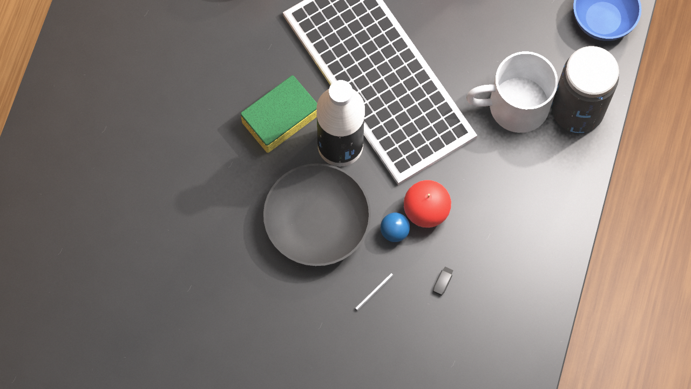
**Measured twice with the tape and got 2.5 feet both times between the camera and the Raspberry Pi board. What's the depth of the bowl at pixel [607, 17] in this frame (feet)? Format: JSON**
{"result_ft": 7.7}

